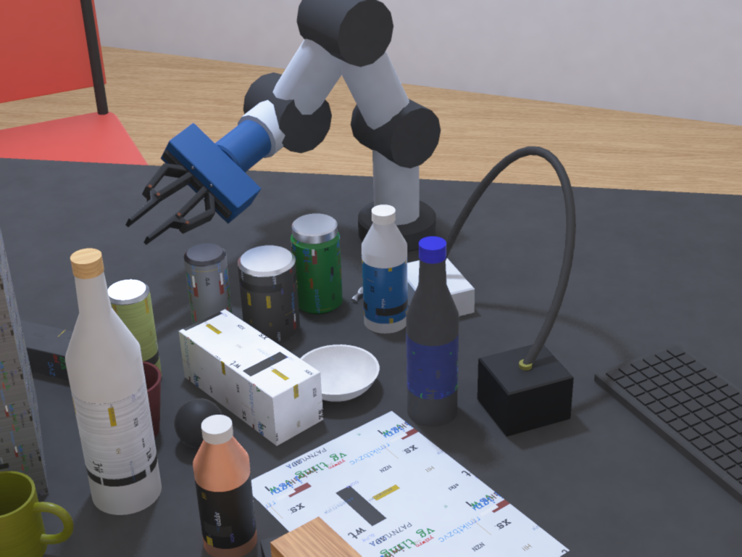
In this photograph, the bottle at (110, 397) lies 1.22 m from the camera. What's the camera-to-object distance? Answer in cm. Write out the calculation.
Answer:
Distance from the camera ≈ 122.0 cm (given)
No estimate is needed, so the answer is 122.0 cm.
